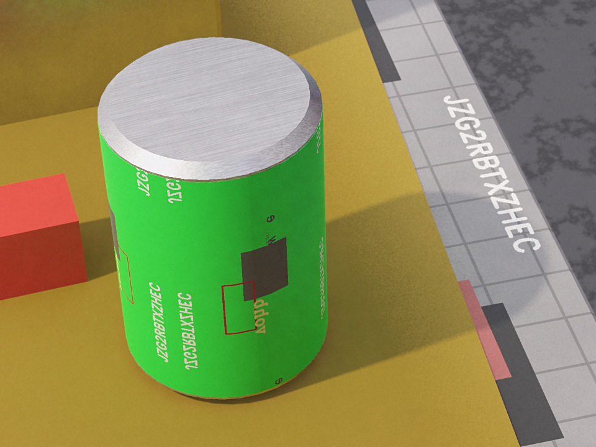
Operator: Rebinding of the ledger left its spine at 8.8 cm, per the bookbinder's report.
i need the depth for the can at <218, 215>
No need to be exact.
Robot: about 56 cm
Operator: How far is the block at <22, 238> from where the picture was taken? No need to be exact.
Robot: about 65 cm
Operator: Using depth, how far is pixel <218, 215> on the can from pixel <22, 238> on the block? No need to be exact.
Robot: about 12 cm
